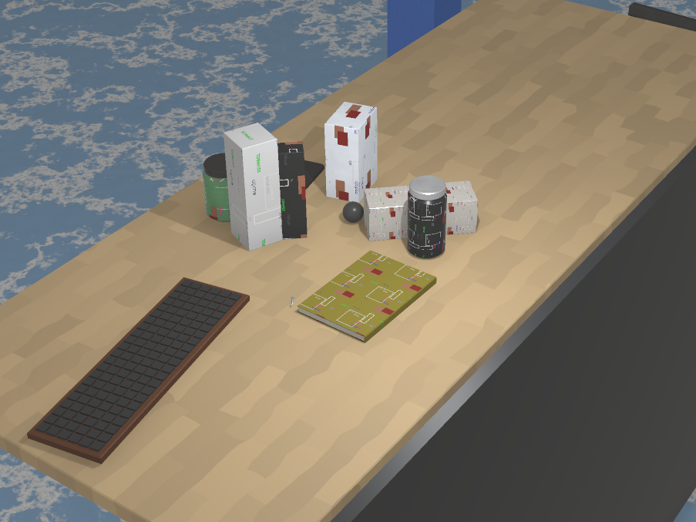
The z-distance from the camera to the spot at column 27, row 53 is 5.1 meters.
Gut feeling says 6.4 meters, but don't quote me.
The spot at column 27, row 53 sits 5.1 meters from the camera.
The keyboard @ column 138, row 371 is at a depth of 1.9 meters.
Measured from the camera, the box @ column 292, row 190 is 2.18 meters away.
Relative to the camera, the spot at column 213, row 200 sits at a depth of 2.26 meters.
